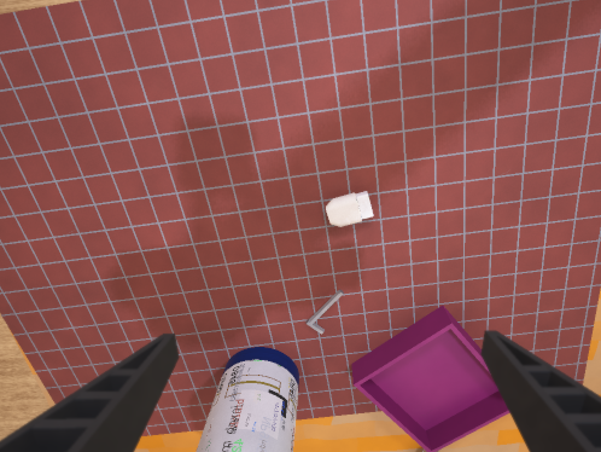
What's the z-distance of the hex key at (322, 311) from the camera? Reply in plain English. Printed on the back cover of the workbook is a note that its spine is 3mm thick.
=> Along the camera's viewing axis, the hex key at (322, 311) is 284mm out.
